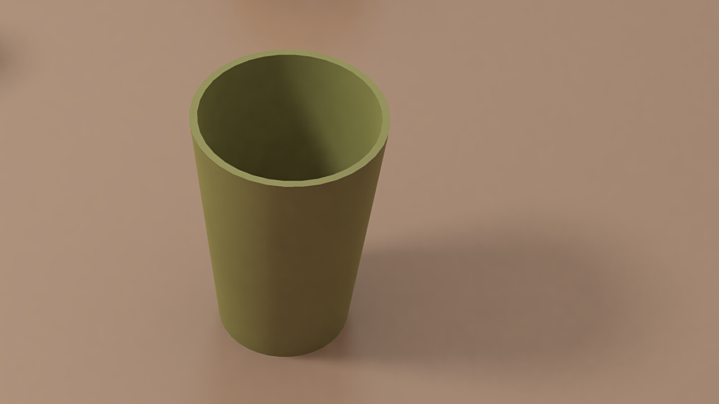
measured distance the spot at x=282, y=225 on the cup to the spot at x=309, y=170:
0.072 meters.
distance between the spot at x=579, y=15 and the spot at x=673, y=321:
0.197 meters.
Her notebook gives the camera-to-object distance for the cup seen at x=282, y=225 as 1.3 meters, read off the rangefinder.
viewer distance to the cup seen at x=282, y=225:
1.3 meters.
